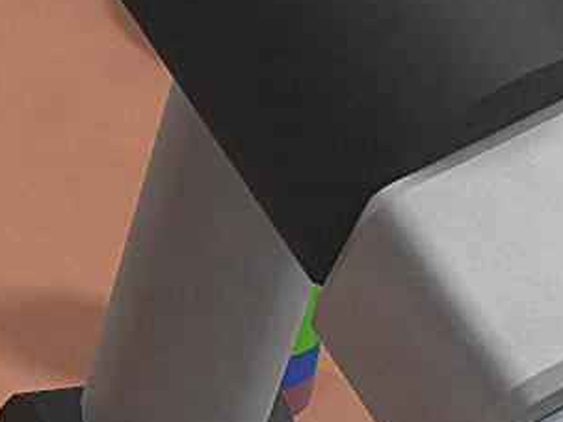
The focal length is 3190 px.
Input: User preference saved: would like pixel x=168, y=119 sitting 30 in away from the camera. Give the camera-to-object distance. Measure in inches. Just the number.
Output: 30.7
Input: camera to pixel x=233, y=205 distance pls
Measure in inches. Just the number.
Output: 30.4
